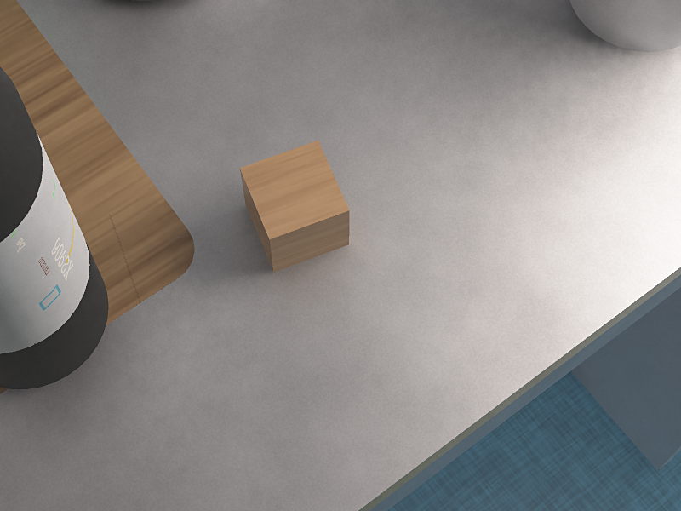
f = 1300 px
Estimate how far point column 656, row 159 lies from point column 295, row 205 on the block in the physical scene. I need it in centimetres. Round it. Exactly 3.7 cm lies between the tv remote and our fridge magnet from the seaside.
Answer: 15 cm
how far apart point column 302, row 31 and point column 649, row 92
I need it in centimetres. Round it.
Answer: 14 cm
